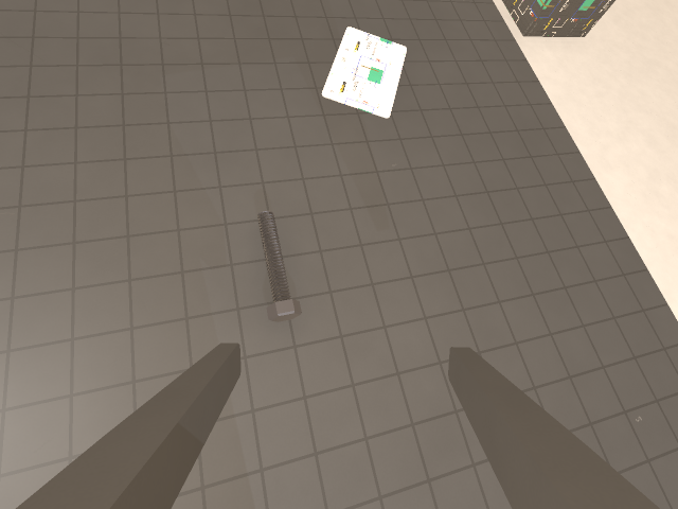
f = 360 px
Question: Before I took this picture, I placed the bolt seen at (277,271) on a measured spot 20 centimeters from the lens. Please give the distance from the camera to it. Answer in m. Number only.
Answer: 0.2

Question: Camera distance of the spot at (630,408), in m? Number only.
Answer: 0.219

